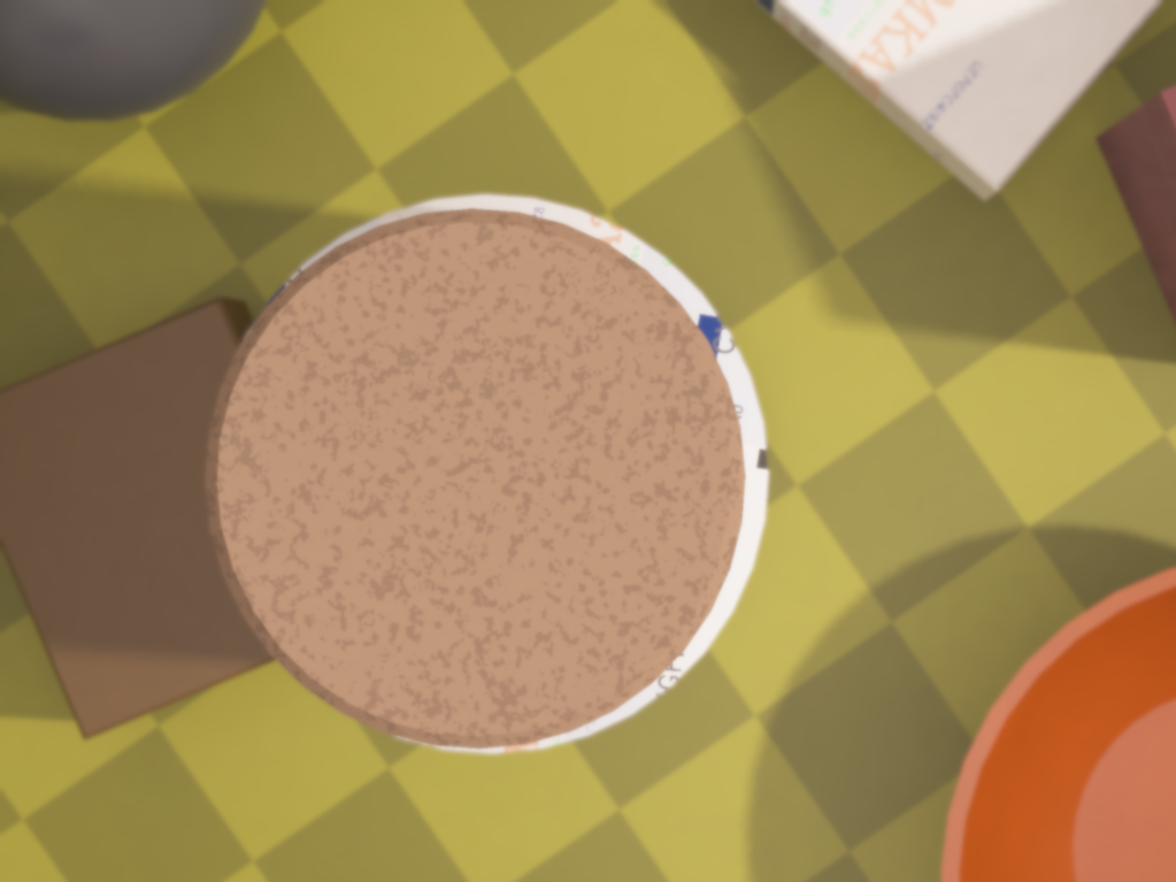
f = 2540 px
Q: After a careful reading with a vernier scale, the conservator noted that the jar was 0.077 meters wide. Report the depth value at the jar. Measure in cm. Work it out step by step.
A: Physical size = 7.7 cm (your figure)
Edges: (234, 359), (742, 588)
Apparent size = √((742 - 234)² + (588 - 359)²) = 557 px
Depth = focal length · physical size / apparent size = 2540 · 7.7 / 557 = 35.1 cm
